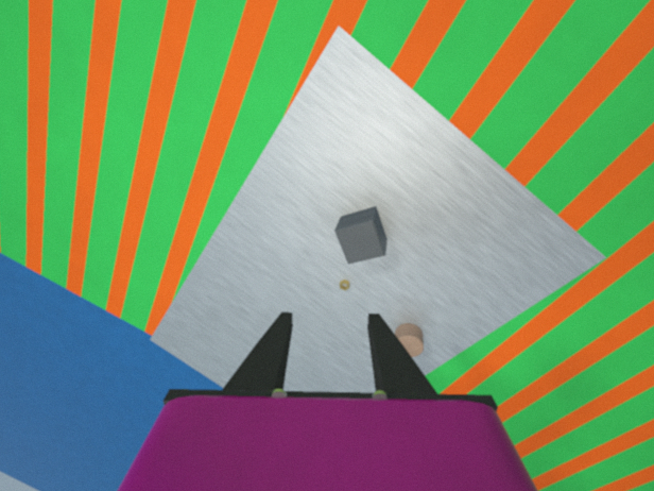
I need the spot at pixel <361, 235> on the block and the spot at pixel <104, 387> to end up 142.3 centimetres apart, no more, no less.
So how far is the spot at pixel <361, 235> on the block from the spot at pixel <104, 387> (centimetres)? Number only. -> 246.9
